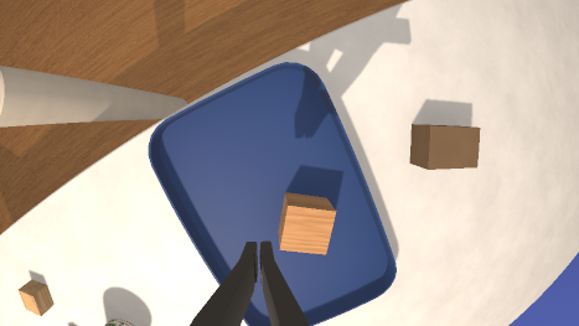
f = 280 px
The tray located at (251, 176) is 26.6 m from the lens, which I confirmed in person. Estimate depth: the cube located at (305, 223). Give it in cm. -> 23.4 centimetres
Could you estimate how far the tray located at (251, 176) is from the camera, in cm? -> About 26.6 centimetres, going by the photo. Is 26.6 m a typo?
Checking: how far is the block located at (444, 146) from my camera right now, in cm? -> 23.8 centimetres
